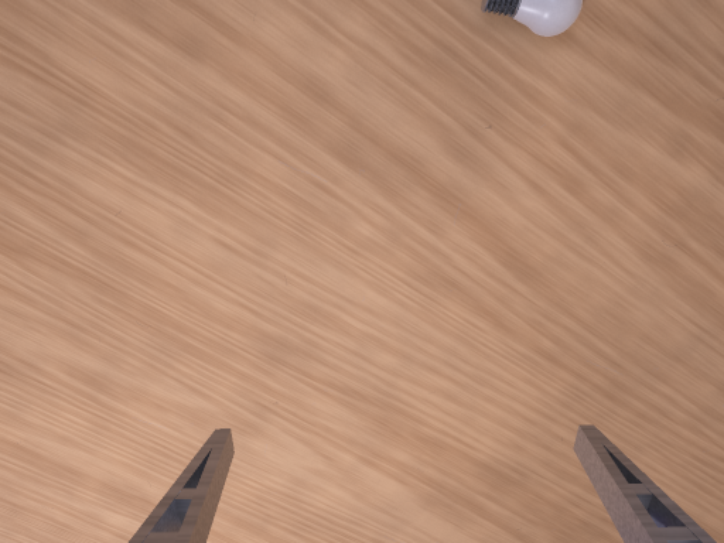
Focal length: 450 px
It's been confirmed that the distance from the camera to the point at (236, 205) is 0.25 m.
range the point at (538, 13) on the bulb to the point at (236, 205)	0.17 m
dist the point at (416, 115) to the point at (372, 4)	0.05 m
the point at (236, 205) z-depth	0.25 m
